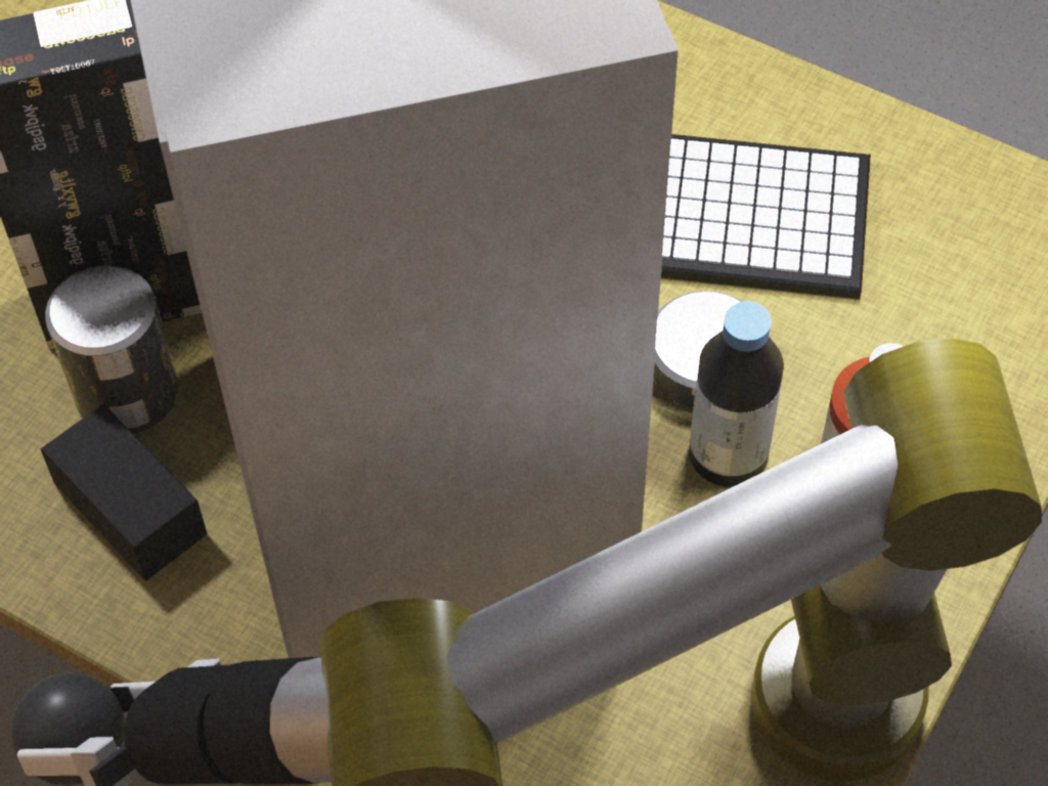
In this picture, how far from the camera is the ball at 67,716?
Around 1.2m
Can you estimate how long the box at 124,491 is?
Around 0.12m
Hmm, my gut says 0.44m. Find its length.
Around 0.12m
